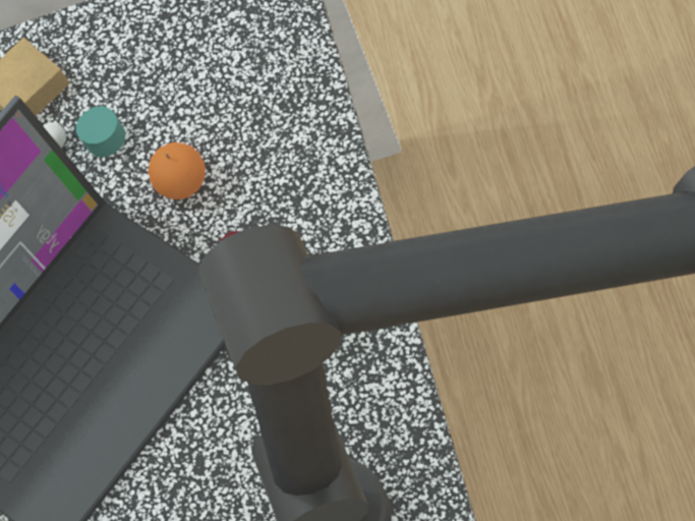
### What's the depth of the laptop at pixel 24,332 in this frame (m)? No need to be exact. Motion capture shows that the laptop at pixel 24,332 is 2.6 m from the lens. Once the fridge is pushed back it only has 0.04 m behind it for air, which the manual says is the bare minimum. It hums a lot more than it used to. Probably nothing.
2.6 m

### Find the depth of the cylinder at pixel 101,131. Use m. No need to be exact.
2.7 m

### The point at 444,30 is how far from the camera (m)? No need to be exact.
3.7 m

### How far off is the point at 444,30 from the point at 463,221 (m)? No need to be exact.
0.4 m

